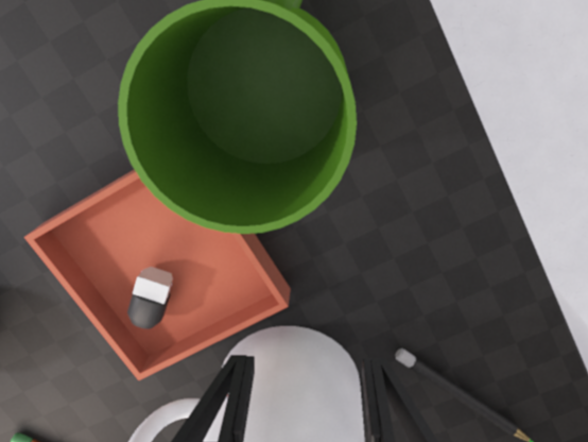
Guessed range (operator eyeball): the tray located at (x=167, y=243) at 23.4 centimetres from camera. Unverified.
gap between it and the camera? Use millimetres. About 309 mm
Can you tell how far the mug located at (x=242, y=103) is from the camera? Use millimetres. About 276 mm
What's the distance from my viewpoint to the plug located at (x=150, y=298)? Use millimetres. About 303 mm
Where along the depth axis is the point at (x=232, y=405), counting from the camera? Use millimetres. About 116 mm
